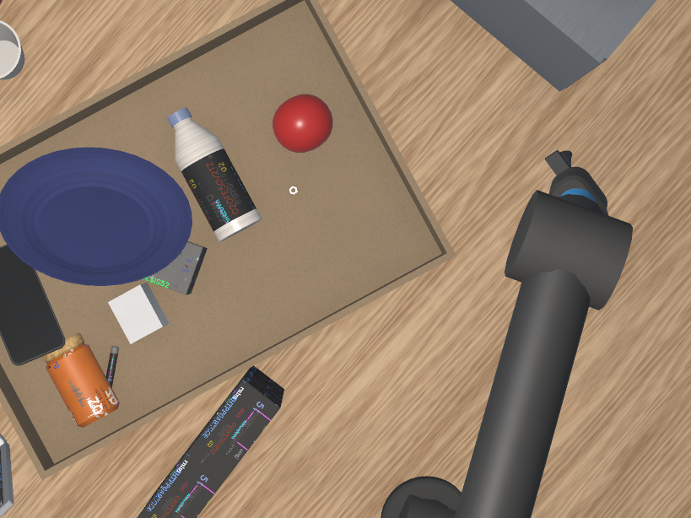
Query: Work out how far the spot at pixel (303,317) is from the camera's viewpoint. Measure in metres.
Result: Its depth is about 2 m.
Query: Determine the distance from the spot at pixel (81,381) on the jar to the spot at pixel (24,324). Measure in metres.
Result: Looks like 0.1 m.
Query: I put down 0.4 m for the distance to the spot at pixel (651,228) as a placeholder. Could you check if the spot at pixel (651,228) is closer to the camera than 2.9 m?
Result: yes
